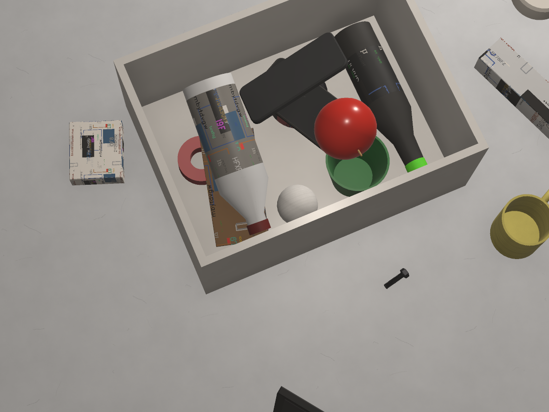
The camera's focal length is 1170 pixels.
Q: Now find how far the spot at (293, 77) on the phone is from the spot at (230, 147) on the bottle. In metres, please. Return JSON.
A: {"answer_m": 0.14}
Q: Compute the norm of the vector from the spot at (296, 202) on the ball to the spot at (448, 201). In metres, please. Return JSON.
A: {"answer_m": 0.23}
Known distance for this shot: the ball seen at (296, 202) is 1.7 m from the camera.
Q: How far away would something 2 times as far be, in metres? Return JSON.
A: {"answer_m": 3.4}
